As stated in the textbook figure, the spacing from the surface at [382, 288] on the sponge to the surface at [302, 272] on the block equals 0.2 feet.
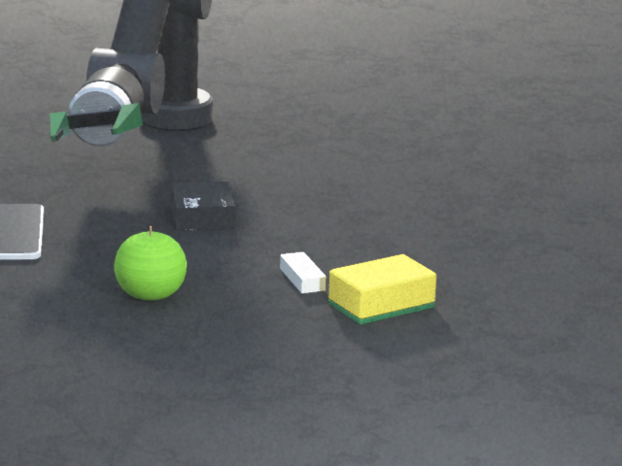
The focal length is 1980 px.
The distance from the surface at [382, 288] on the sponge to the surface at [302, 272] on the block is 0.2 feet.
